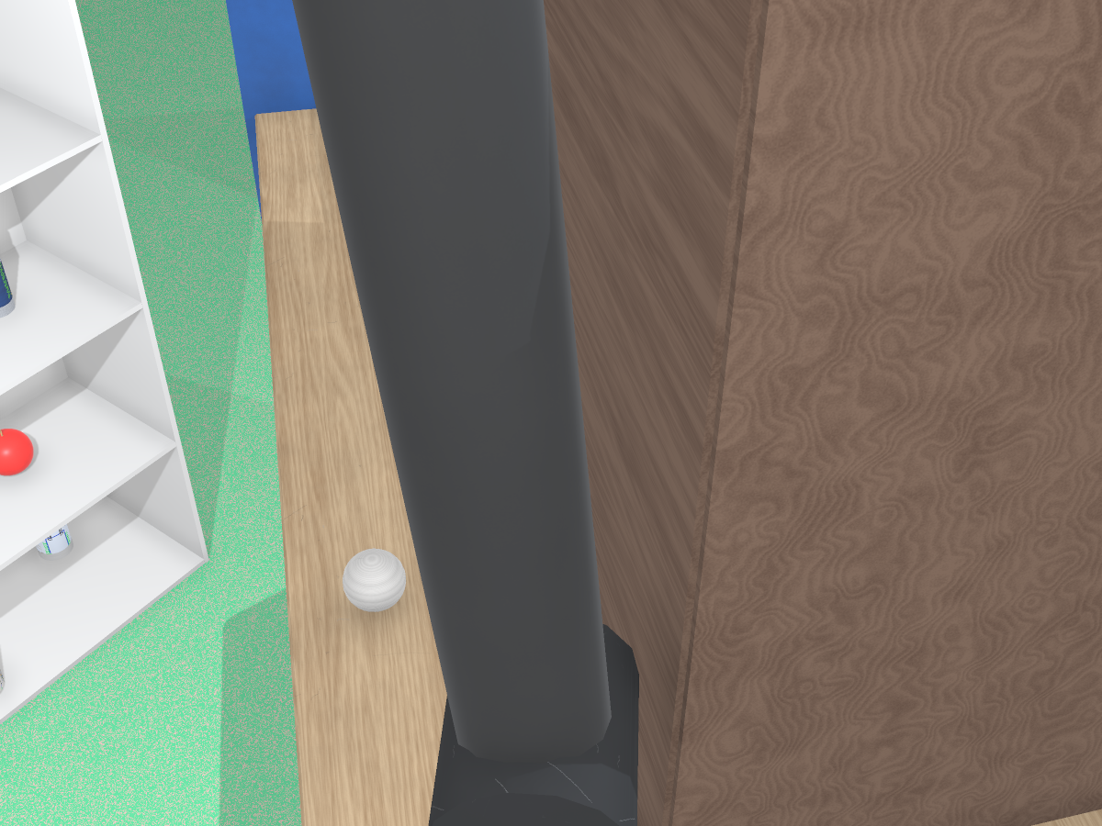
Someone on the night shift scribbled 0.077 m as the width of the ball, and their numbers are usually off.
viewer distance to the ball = 0.832 m
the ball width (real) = 0.039 m
